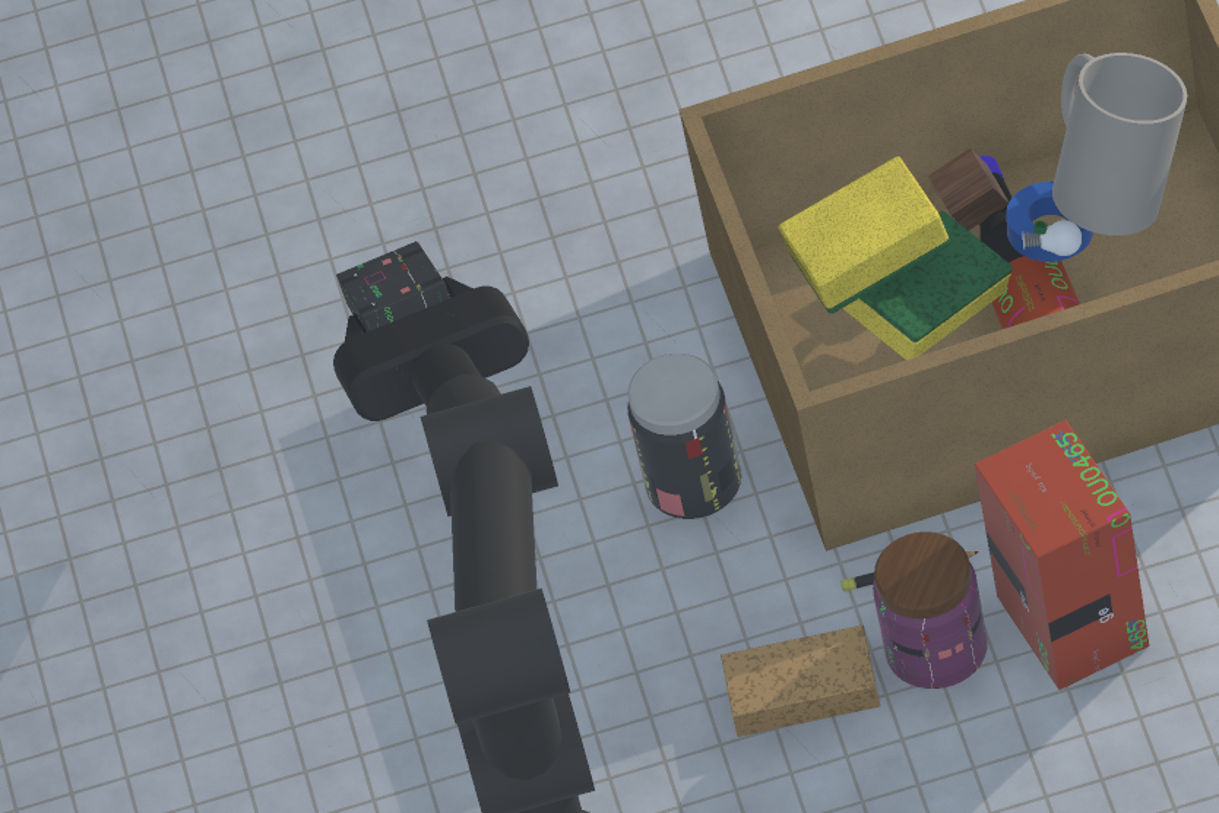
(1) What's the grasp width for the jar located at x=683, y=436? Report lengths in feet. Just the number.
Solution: 0.2
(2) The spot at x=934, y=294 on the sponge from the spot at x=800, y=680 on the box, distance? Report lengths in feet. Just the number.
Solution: 1
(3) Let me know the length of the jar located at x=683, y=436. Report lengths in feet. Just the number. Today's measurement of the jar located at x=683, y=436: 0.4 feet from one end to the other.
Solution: 0.4
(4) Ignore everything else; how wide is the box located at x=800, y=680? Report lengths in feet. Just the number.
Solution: 0.2
